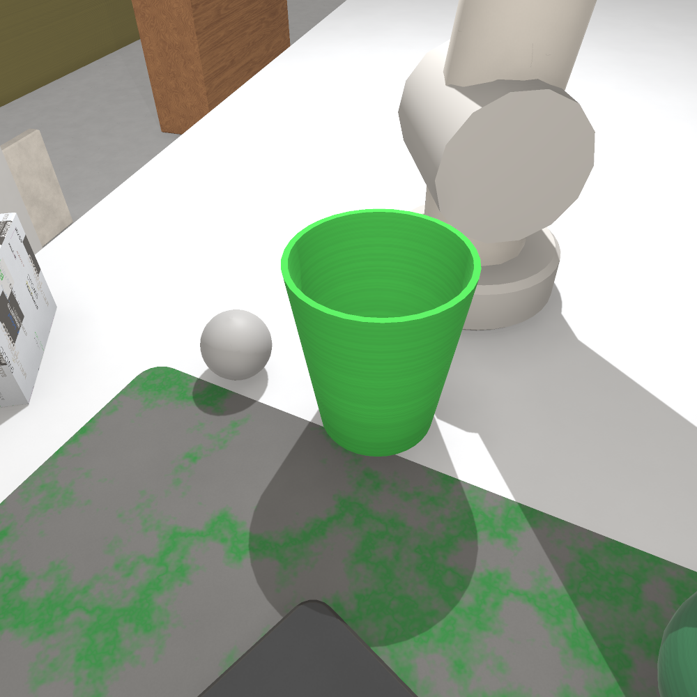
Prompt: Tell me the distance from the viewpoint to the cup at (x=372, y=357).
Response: 24.6 cm

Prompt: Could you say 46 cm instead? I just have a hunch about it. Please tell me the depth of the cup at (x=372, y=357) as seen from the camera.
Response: 24.6 cm

